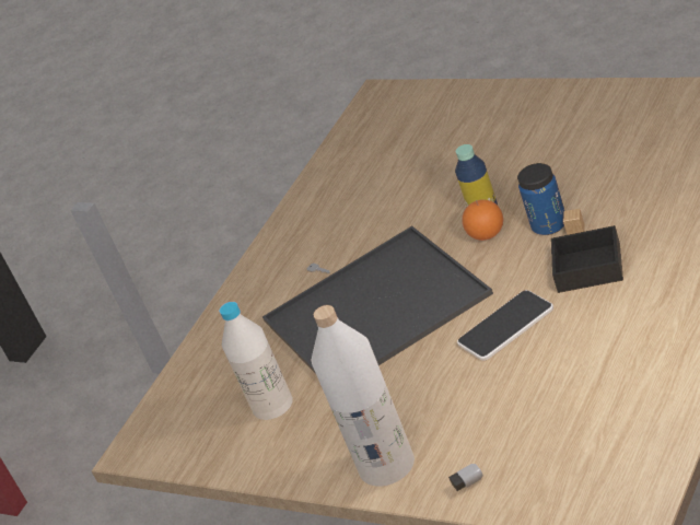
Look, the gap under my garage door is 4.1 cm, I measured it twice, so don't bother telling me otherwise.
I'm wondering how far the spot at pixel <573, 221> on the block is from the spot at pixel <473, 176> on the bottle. Approximately 20 cm
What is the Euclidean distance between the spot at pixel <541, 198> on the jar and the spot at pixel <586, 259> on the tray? Approximately 13 cm
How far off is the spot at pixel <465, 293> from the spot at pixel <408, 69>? Approximately 250 cm
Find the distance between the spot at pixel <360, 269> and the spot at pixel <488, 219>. Approximately 25 cm
